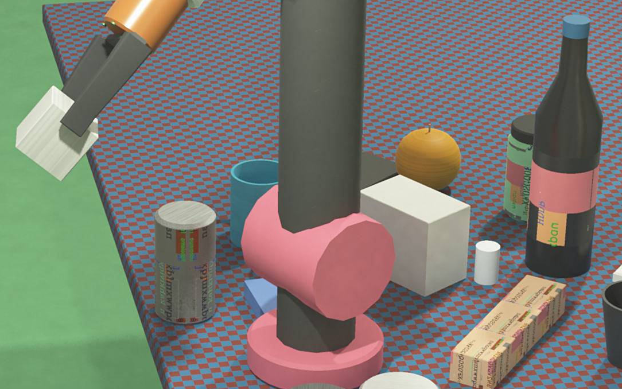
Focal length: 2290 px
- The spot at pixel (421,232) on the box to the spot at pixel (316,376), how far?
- 0.26 m
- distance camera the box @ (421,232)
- 2.54 m
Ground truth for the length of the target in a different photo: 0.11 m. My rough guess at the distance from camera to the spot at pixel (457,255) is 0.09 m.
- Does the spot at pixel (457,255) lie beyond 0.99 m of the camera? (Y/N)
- Y
